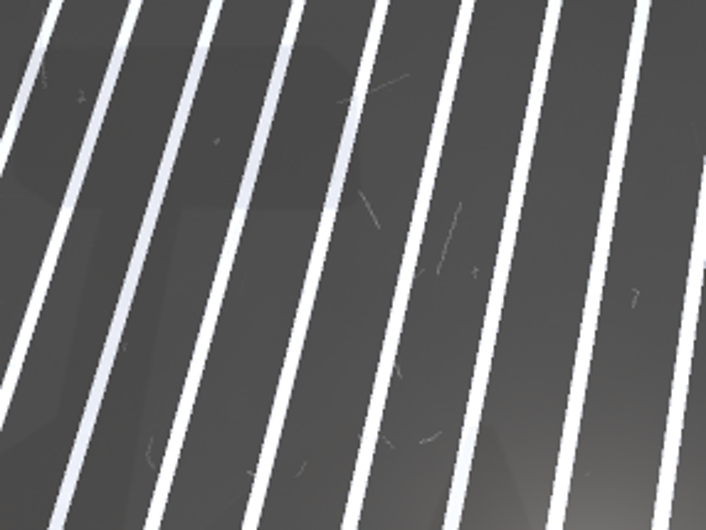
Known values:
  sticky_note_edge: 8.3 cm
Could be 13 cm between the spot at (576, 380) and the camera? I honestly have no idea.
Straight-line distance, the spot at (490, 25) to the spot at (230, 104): 6.6 cm.
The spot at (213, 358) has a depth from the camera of 21.6 cm.
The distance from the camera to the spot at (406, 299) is 21.4 cm.
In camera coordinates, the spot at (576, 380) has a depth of 20.1 cm.
